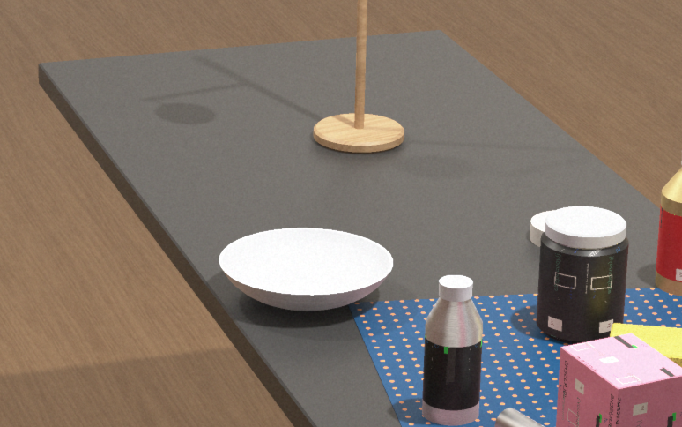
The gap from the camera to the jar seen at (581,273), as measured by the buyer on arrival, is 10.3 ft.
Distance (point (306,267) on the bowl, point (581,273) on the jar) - 1.3 ft
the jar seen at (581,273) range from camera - 10.3 ft
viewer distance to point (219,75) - 13.4 ft
